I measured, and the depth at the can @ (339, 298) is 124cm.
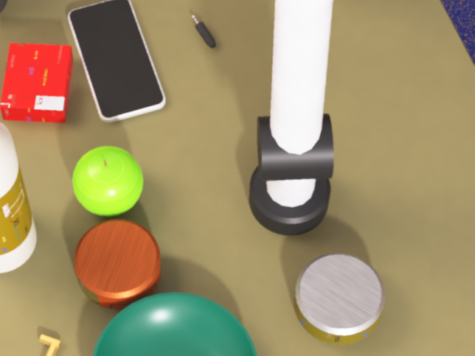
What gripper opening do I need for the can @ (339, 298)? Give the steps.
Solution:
Depth ≈ 124.0 cm (your figure)
Endpoints: (294, 298), (384, 298)
Span in the image = 384 − 294 = 90 px
Focal length ≈ 1350 px
True span = depth × span in the image / focal length = 124.0 × 90 / 1350 = 8.3 cm
